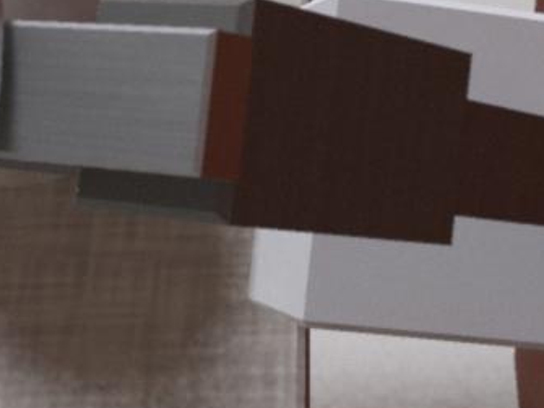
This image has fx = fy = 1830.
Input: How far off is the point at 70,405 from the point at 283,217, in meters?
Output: 0.287
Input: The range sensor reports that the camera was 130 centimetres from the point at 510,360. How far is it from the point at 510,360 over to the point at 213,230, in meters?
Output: 0.849
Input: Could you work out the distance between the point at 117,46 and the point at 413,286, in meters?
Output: 0.116
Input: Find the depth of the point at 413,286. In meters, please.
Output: 0.265
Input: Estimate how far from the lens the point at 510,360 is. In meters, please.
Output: 1.3
